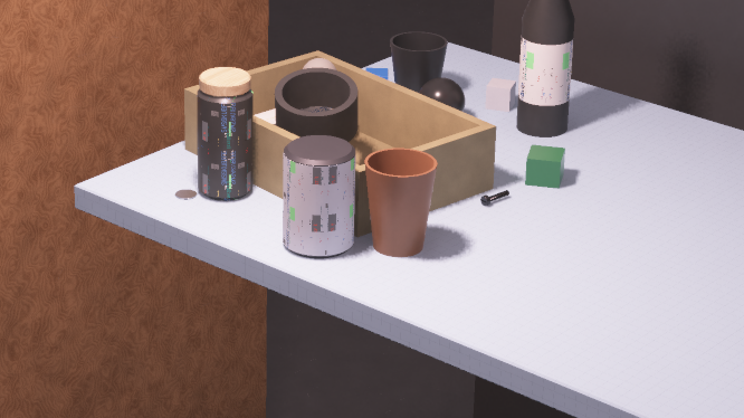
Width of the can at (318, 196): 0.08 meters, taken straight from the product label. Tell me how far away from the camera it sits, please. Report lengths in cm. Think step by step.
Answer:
Real size ≈ 8.0 cm (as stated)
Edges: (282, 195), (354, 197)
Size in pixels = √((354 − 282)² + (197 − 195)²) = 72 px
Focal length ≈ 2110 px
Depth = focal length × real size / size in pixels = 2110 × 8.0 / 72 = 234.4 cm
